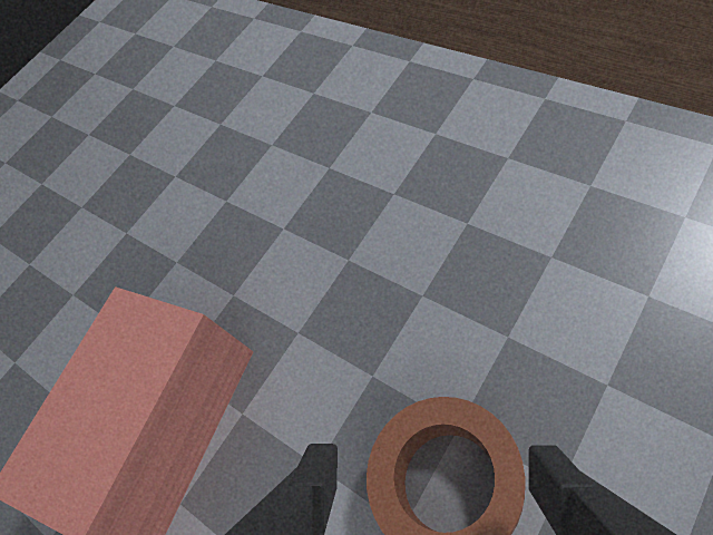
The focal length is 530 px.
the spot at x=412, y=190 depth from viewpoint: 25 cm
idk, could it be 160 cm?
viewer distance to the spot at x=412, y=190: 25 cm
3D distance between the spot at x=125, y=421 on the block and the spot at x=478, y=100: 21 cm
